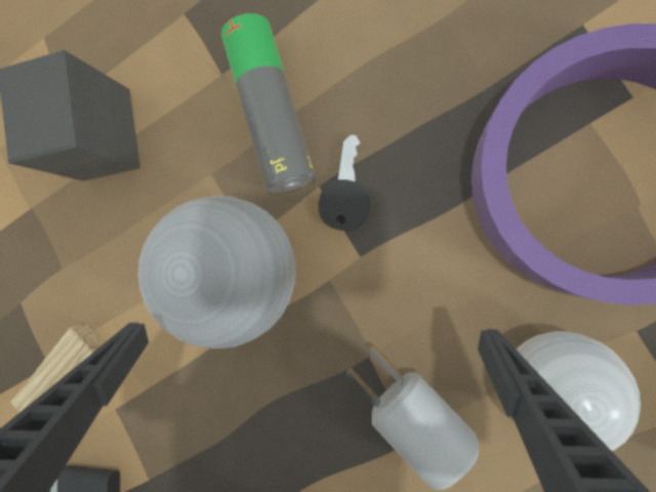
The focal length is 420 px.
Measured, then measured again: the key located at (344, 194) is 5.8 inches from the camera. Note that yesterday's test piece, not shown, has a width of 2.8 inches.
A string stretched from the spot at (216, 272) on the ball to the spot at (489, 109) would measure 4.1 inches.
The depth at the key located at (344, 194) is 5.8 inches.
